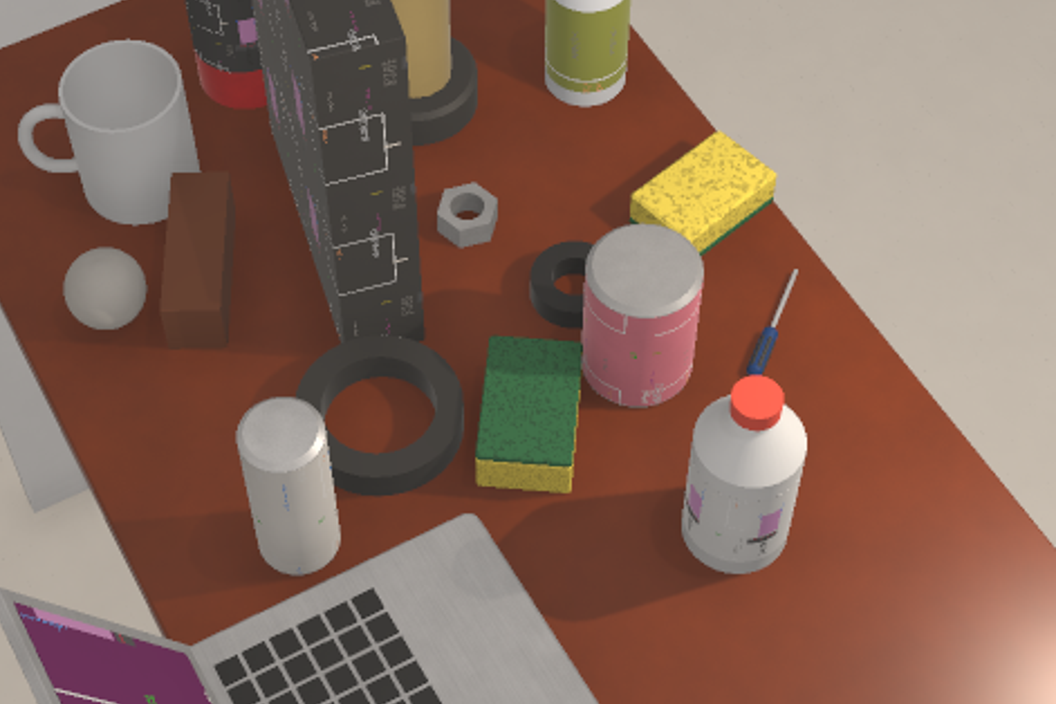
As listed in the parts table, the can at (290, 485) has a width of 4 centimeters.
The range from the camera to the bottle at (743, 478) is 96 centimeters.
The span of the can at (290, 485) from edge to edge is 4 centimeters.
